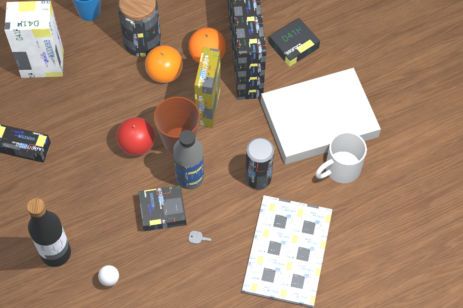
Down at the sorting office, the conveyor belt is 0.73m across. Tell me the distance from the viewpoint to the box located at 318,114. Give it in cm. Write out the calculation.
Physical size ~ 21.0 cm
Opposite edges: (271, 129), (368, 101)
Apparent size = sqrt((368 - 271)**2 + (129 - 101)**2) = 101 px
Focal length ~ 1010 px
Distance from the camera = focal length * physical size / apparent size = 1010 * 21.0 / 101 = 210.0 cm
